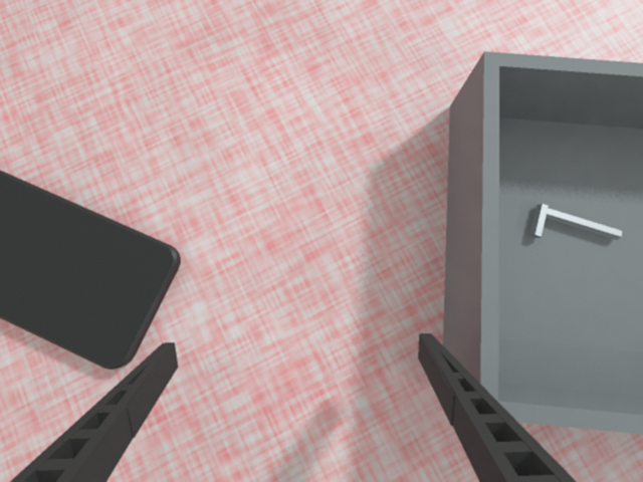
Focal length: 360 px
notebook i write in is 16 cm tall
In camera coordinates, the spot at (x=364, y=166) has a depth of 21 cm.
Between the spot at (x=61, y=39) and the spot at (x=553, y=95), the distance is 29 cm.
